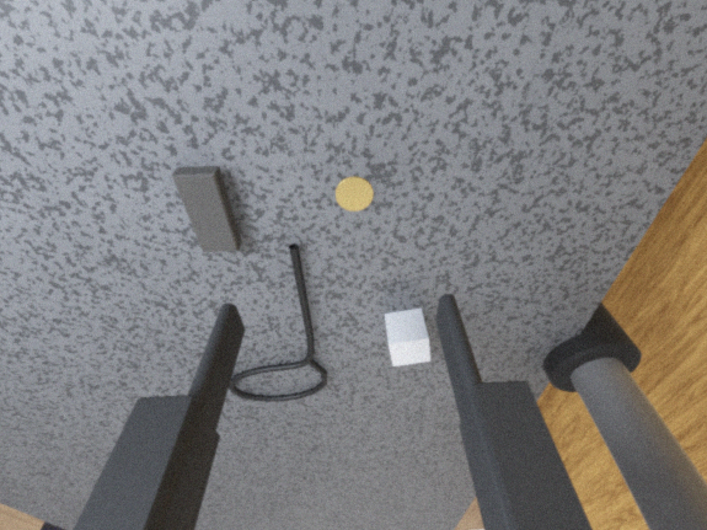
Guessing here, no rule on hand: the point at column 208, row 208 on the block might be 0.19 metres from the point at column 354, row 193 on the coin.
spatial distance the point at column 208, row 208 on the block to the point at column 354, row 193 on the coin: 0.09 metres.
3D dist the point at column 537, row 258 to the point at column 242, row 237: 0.23 metres.
